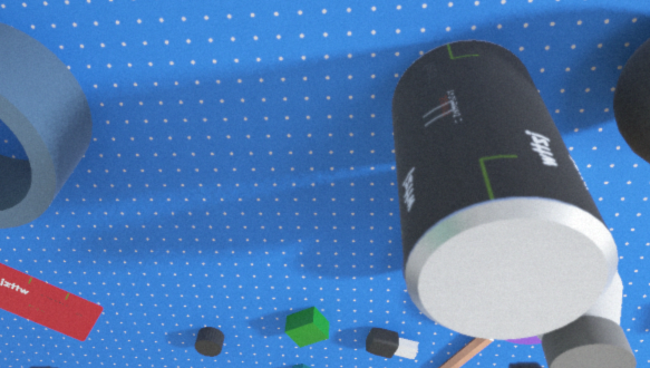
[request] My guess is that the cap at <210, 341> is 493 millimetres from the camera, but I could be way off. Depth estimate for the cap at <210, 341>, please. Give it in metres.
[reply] 0.397
